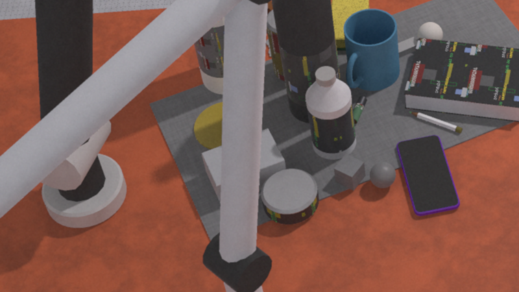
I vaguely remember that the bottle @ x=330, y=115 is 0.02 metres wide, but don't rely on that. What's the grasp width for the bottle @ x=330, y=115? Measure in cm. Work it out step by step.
Distance ≈ 179.6 cm
Endpoints: (308, 115), (352, 110)
Apparent size = √((352 - 308)² + (115 - 110)²) = 44 px
Focal length ≈ 1190 px
Actual size = distance × apparent size / focal length = 179.6 × 44 / 1190 = 6.6 cm
